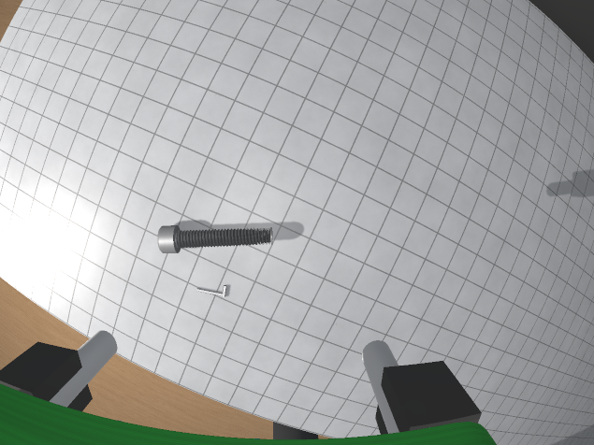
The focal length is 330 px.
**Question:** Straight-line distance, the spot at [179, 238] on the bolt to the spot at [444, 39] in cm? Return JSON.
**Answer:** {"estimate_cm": 41.5}

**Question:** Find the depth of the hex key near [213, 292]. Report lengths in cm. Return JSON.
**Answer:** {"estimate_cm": 36.4}

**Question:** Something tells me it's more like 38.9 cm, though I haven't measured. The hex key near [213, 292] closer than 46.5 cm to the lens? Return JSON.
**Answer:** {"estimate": true}

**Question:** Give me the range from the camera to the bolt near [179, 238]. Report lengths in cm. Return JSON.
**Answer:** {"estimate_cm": 33.7}

